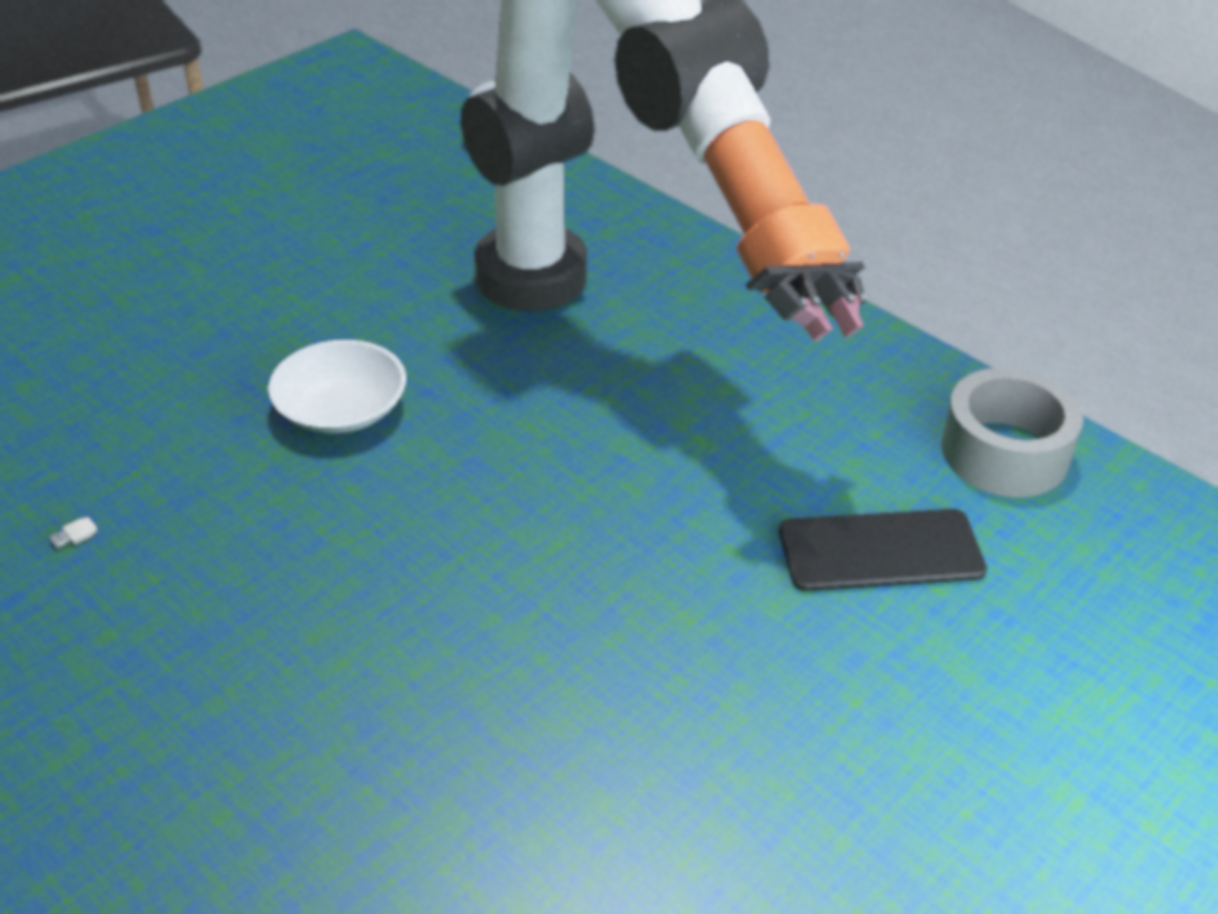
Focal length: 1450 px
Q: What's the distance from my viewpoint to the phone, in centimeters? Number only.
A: 109
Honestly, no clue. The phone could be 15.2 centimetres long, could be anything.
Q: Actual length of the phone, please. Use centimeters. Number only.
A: 14.7
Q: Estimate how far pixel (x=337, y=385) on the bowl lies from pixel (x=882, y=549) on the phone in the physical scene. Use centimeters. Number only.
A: 47.5
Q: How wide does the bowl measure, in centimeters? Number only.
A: 10.8
